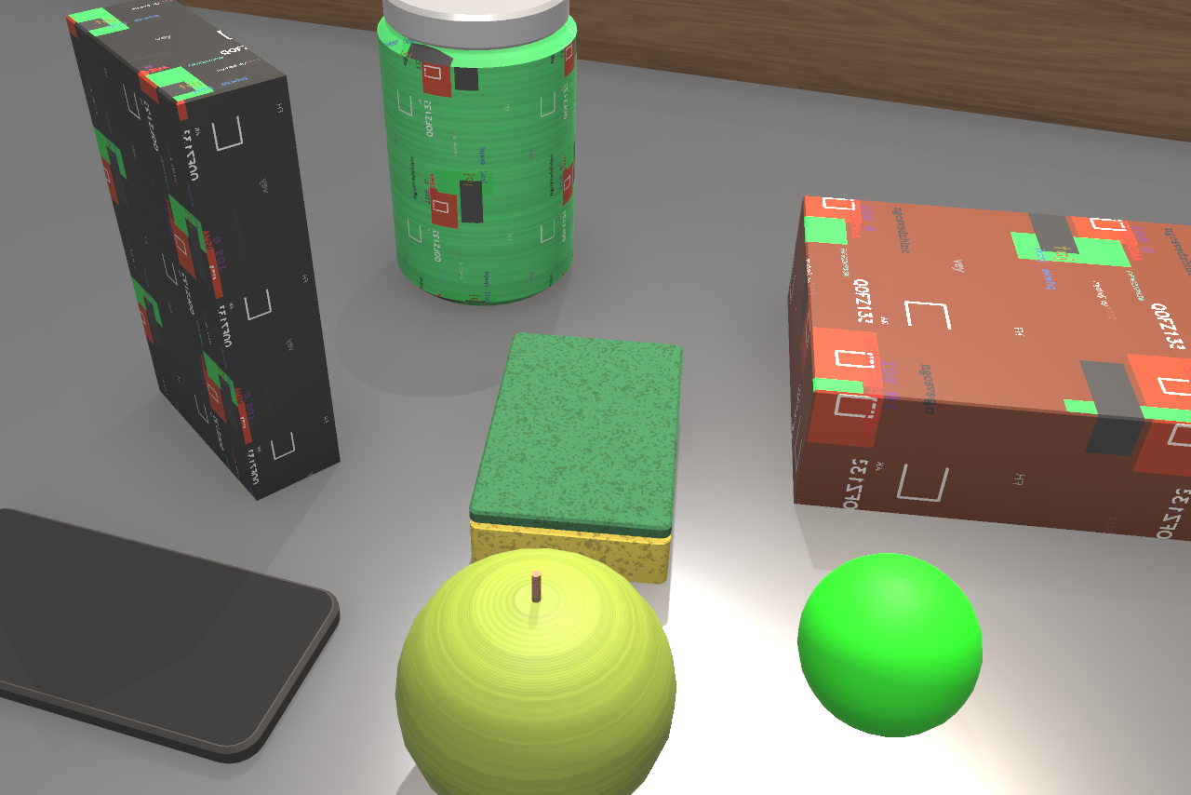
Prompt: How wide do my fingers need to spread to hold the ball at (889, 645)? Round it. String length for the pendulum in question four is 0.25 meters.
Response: Roughly 0.05 meters.

